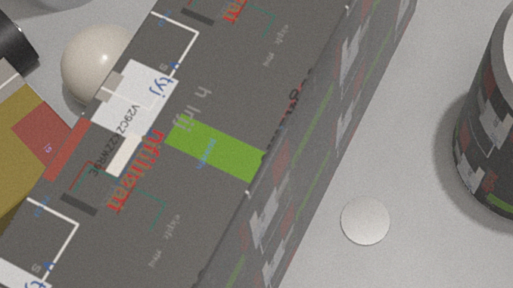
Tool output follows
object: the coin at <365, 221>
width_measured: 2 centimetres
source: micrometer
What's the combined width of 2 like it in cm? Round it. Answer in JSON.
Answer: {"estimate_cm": 4}
